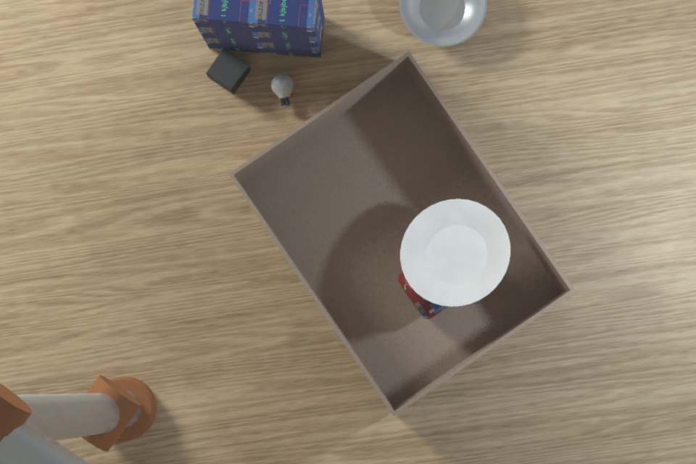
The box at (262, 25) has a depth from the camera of 2.2 m.
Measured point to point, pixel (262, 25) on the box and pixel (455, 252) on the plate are 0.41 m apart.
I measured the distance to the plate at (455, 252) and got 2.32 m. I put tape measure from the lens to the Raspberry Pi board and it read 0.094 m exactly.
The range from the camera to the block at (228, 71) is 2.38 m.
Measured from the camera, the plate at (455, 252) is 2.32 m away.
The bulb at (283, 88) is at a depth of 2.4 m.
